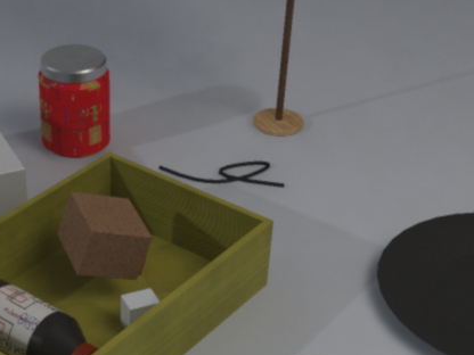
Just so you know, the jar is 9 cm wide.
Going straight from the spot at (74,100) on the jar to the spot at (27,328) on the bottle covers 43 cm.
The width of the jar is 9 cm.
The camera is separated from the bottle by 103 cm.
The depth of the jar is 135 cm.
